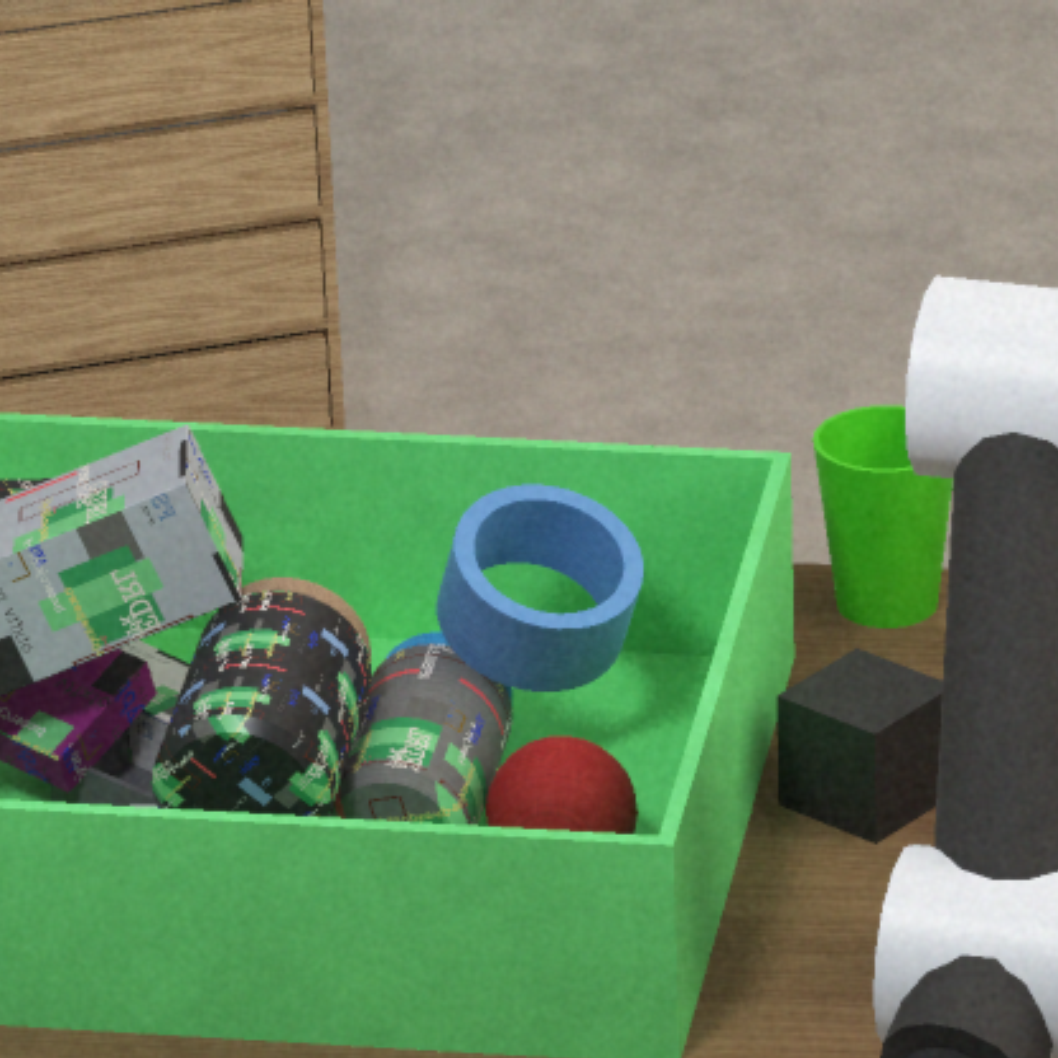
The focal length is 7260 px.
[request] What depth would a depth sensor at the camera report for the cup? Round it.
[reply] That's 3.8 m.
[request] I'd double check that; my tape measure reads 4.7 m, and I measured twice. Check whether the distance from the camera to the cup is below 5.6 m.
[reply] Yes.
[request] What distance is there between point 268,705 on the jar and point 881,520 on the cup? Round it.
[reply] It comes to 0.5 m.
